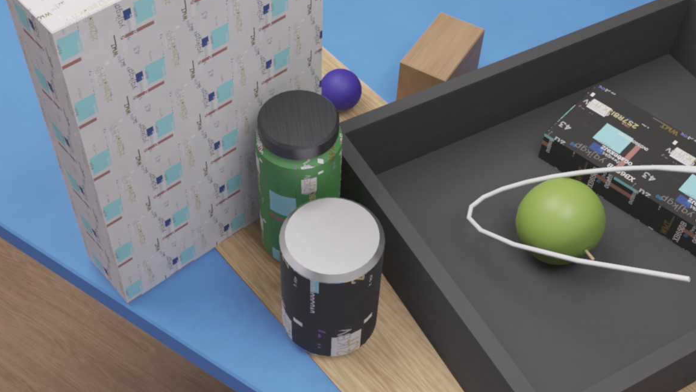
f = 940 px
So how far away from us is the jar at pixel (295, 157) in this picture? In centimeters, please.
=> 66 centimetres.
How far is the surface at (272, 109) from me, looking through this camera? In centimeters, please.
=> 67.4 centimetres.
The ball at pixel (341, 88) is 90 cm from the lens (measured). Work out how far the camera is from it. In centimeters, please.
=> 90 centimetres.
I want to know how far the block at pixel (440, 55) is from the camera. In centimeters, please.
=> 89.3 centimetres.
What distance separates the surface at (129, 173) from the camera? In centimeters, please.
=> 68.1 centimetres.
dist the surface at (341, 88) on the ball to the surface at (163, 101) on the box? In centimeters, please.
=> 27.6 centimetres.
